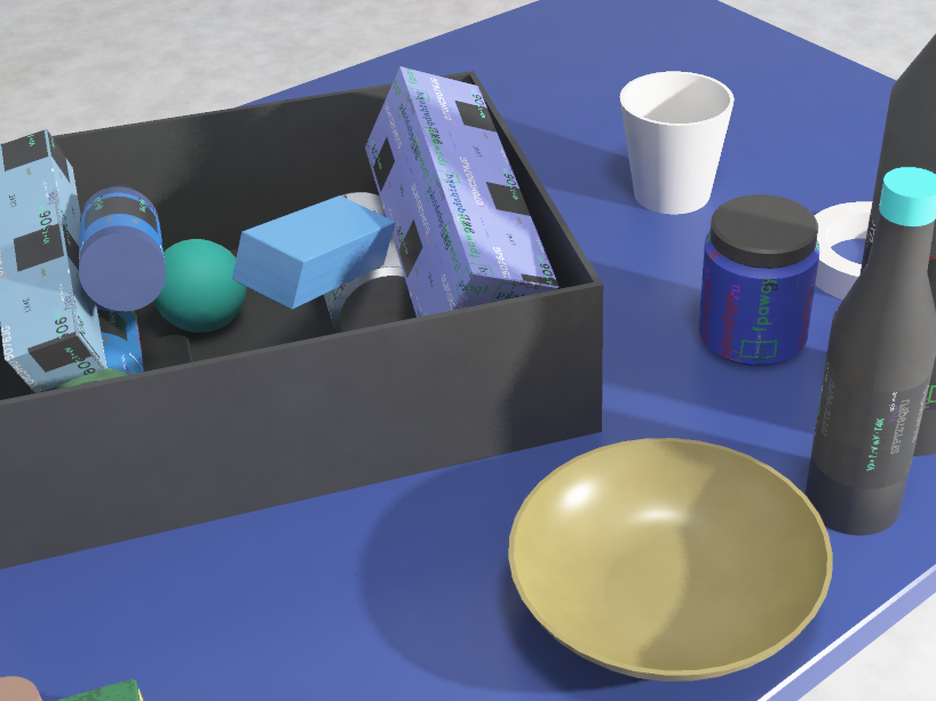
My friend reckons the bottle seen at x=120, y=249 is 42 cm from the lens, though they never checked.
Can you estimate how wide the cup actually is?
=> 7.5 cm
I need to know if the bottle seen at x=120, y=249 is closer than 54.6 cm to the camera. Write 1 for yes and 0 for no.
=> 0
